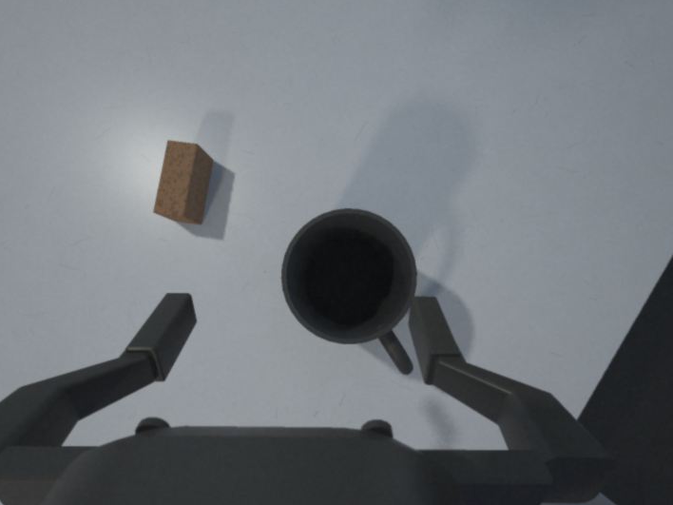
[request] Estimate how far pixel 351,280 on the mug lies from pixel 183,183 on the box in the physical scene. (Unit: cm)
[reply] Close to 15.6 cm.
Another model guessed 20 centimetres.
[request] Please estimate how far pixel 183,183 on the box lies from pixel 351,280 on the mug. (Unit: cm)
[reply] About 15.6 cm apart.
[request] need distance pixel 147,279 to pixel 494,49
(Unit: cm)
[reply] Looks like 37.6 cm.
